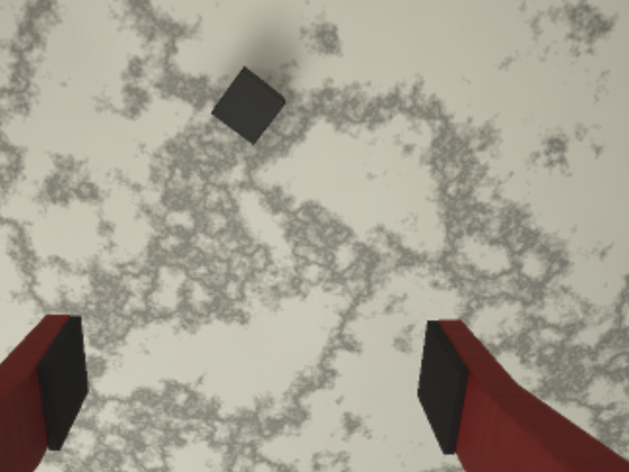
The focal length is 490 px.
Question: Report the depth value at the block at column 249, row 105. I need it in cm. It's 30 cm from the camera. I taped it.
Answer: 30 cm.

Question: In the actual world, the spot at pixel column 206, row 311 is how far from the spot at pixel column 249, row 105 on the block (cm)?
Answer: 18 cm.

